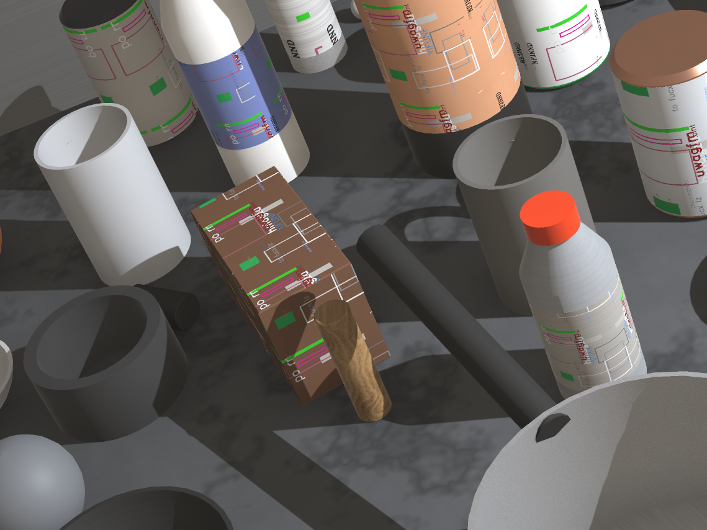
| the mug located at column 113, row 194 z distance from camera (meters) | 1.18 |
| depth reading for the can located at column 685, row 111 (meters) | 1.036 |
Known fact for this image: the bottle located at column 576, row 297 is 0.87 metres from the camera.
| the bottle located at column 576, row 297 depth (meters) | 0.87 |
